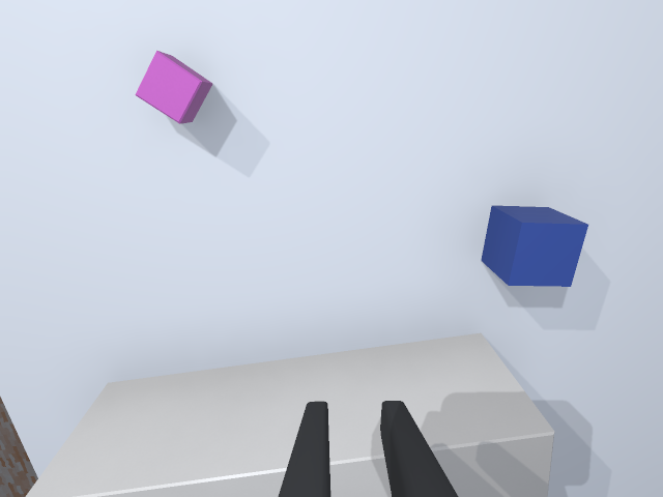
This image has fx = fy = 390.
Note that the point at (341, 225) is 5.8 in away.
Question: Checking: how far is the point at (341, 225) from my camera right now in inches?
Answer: 5.8 in

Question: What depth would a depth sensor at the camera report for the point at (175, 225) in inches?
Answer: 5.7 in

